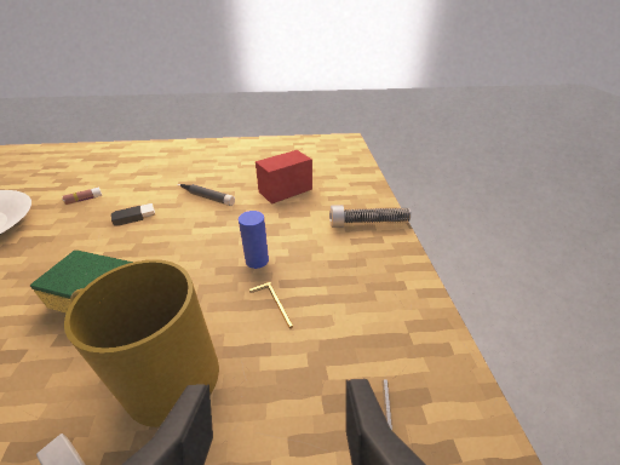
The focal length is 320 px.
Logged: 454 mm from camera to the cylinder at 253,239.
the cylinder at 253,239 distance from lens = 454 mm
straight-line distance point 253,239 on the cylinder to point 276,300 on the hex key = 92 mm
